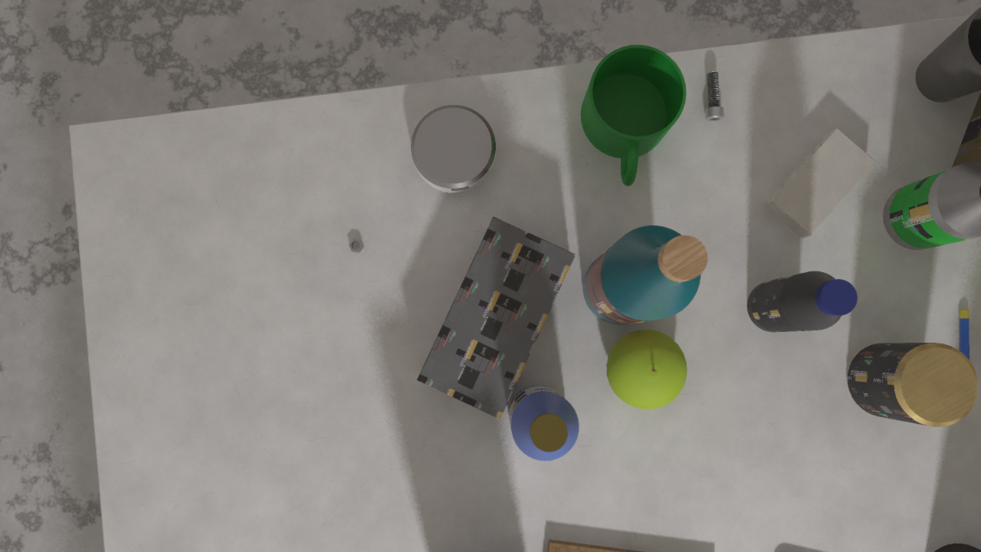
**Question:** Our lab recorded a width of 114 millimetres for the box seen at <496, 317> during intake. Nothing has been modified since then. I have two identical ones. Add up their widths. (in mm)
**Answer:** 228 millimetres.

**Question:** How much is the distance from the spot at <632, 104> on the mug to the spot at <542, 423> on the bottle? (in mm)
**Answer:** Around 491 millimetres.

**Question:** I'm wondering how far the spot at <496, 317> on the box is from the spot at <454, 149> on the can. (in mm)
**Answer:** Around 232 millimetres.

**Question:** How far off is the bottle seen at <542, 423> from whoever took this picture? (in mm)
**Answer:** Around 896 millimetres.

